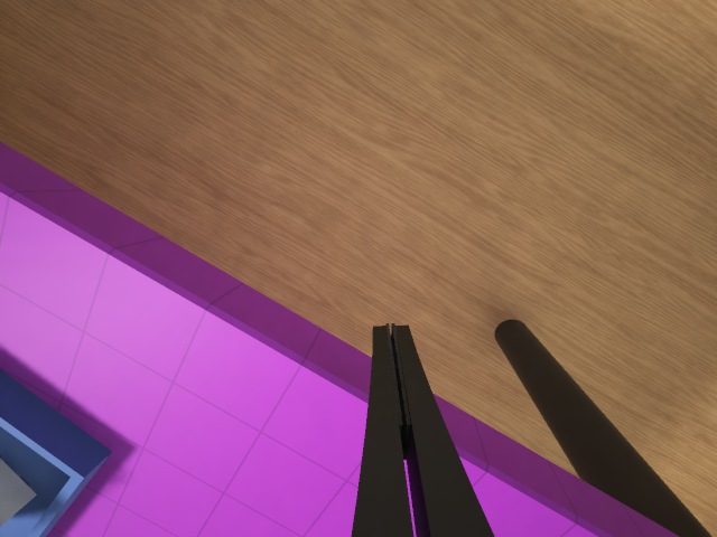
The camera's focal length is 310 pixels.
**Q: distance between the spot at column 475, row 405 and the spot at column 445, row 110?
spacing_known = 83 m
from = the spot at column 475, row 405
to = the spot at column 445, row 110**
I think there's been a mix-up: it looks like 83.3 cm, not 83 m.

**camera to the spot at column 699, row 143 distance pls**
70.8 cm.

